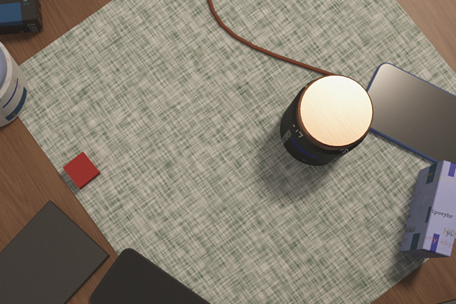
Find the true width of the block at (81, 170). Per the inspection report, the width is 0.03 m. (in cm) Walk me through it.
Actual span ≈ 3.0 cm (your figure)
No estimate is needed, so the answer is 3.0 cm.
